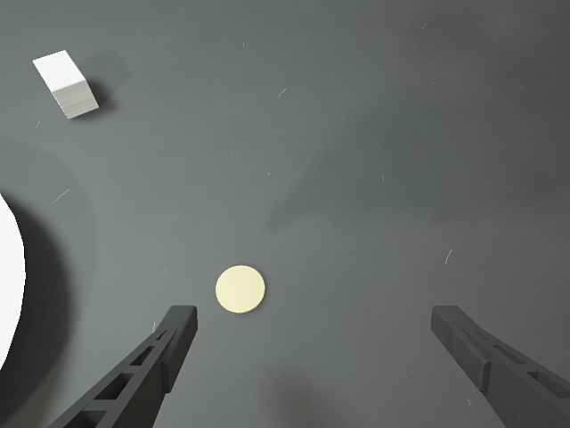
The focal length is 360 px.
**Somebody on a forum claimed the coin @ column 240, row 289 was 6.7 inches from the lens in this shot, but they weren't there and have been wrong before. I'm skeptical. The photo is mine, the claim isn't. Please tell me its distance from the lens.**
The depth is 7.5 inches.

